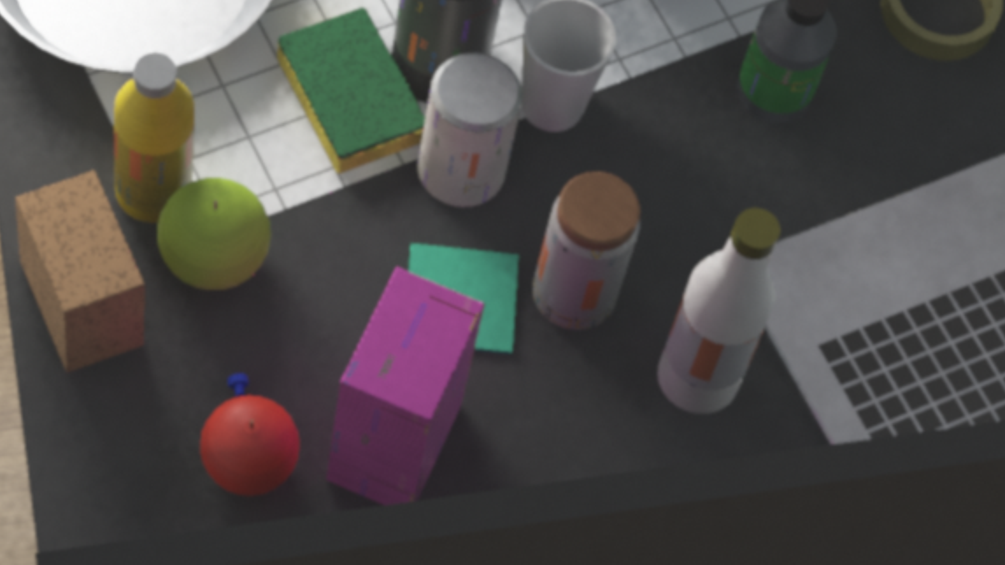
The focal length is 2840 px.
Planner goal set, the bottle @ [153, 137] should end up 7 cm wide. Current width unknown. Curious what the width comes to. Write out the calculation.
Depth ≈ 201.7 cm
Edges: (114, 137), (193, 137)
Apparent size = 193 - 114 = 79 px
Actual size = depth · apparent size / focal length = 201.7 · 79 / 2840 = 5.6 cm
